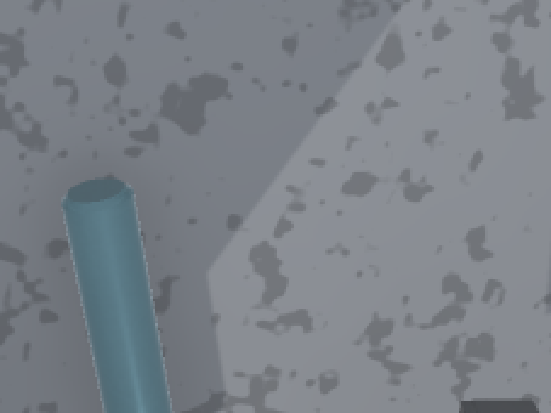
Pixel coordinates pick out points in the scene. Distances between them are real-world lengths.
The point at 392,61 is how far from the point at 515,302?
Close to 1.5 inches.
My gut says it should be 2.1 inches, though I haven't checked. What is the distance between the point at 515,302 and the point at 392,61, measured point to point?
The distance is about 1.5 inches.
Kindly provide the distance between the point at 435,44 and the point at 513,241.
Around 1.2 inches, point to point.
